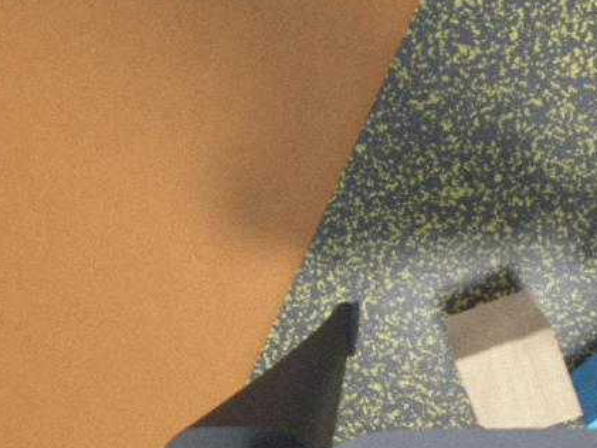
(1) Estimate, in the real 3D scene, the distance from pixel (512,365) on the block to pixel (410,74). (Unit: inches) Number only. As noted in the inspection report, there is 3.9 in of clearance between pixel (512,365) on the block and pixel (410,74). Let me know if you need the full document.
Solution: 3.9
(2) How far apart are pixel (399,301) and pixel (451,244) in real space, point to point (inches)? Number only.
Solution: 1.1
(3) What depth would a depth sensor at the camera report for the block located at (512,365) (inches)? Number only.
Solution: 5.3
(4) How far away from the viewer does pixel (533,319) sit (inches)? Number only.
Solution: 5.4
